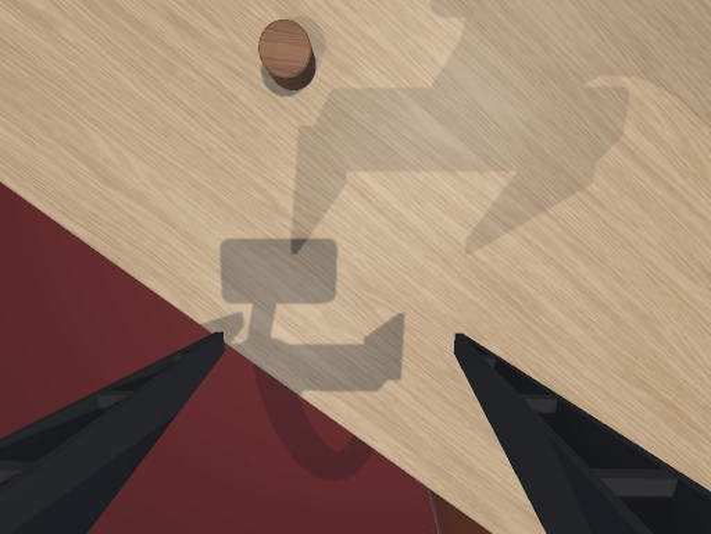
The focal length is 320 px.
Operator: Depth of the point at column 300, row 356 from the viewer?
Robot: Approx. 239mm
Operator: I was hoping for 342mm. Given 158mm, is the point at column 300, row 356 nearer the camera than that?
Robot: No
